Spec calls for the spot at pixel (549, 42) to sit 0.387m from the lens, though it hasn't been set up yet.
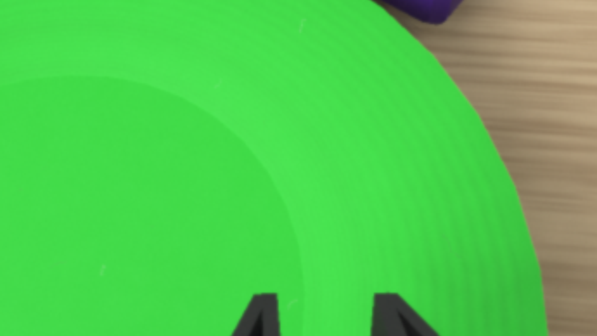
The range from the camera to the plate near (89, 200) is 0.135m.
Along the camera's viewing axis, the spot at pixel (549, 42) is 0.158m out.
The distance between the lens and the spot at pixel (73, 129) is 0.143m.
